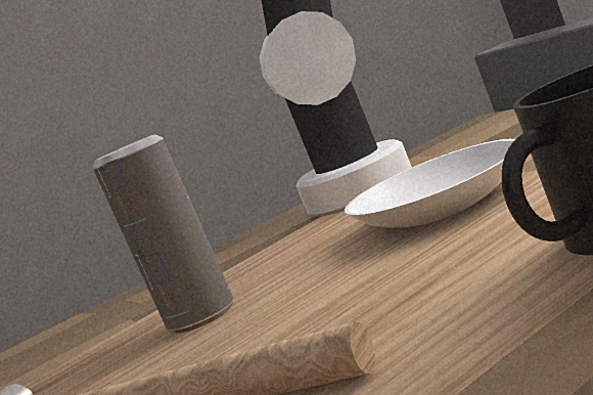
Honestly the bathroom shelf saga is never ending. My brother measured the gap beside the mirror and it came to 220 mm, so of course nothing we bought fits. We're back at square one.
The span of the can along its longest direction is 134 mm.
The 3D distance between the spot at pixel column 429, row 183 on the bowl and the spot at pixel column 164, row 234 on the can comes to 228 mm.
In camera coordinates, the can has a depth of 666 mm.
